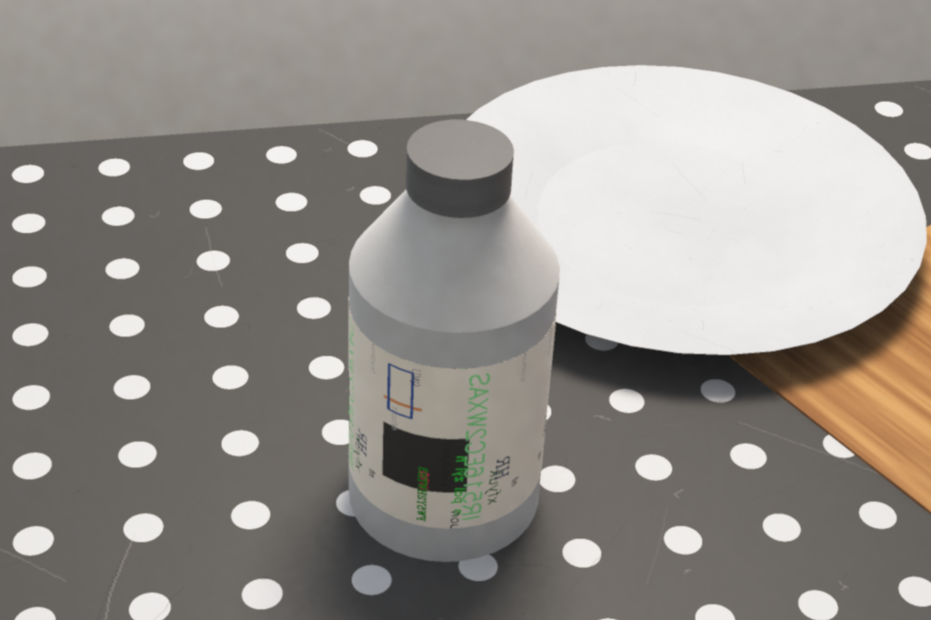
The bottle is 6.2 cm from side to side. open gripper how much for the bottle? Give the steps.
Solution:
Real span = 6.2 cm (as stated)
So the width is 6.2 cm.
